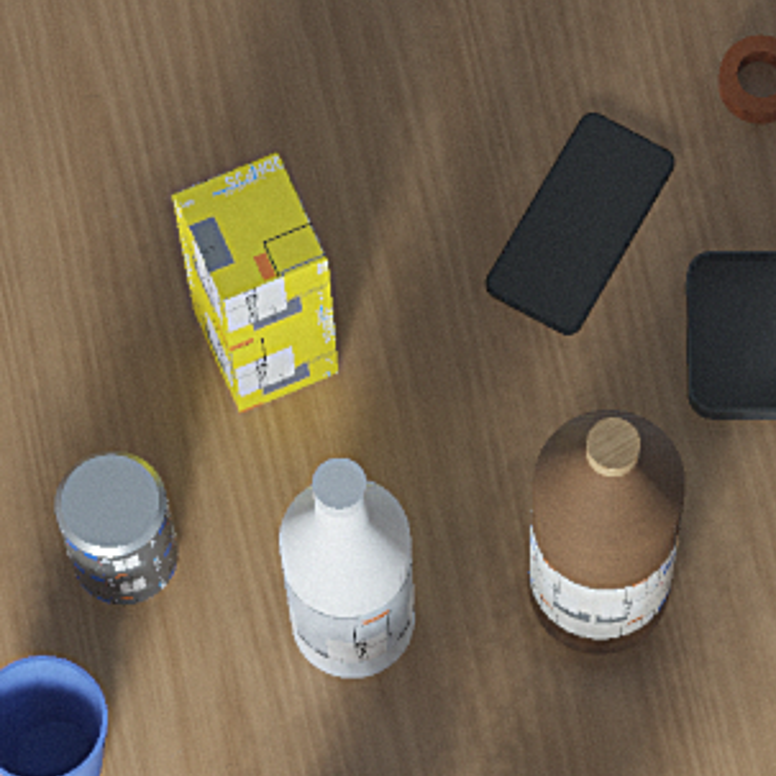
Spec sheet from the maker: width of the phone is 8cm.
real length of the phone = 17cm
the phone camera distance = 345cm
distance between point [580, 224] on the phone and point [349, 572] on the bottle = 45cm
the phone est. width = 8cm
